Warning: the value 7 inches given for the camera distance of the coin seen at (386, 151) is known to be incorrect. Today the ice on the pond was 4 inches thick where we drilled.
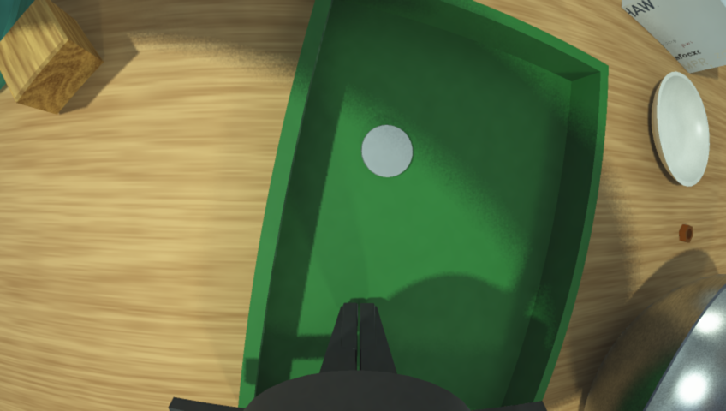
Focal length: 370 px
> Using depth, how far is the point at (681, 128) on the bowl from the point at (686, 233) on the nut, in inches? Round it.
about 3 inches
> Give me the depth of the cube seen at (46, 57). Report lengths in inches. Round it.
about 4 inches
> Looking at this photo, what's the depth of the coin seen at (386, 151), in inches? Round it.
about 6 inches
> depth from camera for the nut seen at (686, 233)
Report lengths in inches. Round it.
about 8 inches
